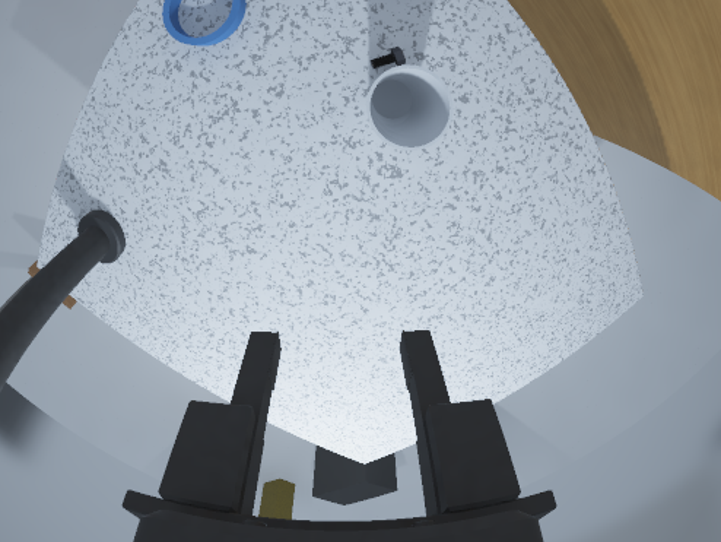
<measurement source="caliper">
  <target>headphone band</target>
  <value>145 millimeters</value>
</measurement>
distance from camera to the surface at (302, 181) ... 389 millimeters
